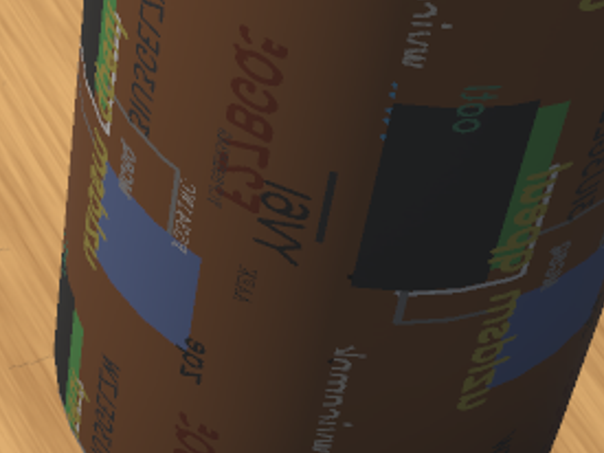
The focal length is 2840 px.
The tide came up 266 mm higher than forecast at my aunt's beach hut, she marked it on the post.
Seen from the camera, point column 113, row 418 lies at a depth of 340 mm.
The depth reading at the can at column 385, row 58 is 265 mm.
